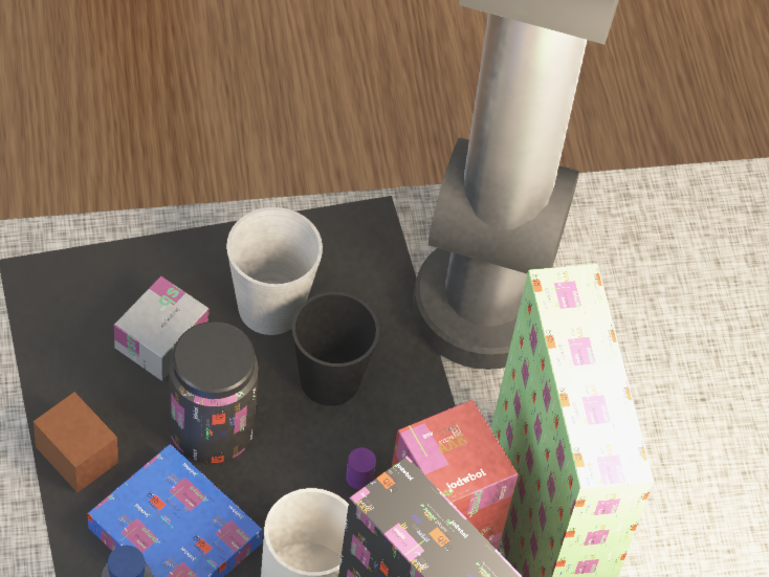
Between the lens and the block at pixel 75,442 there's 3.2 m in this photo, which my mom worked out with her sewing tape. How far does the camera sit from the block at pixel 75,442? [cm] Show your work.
Depth = 320.0 cm (as stated)
No estimate is needed, so the answer is 320.0 cm.
